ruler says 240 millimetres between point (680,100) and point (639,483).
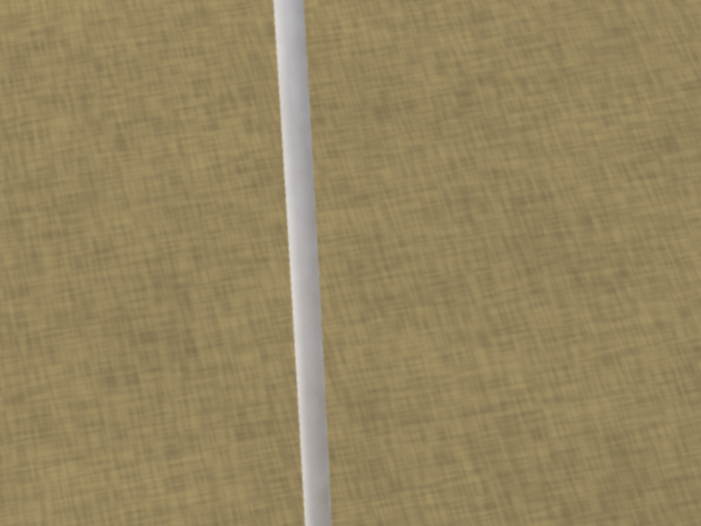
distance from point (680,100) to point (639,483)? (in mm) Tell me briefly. It comes to 240 millimetres.
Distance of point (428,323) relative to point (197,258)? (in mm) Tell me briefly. I get 116 millimetres.
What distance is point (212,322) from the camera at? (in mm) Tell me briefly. It's 1333 millimetres away.
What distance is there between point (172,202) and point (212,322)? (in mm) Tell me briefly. 79 millimetres
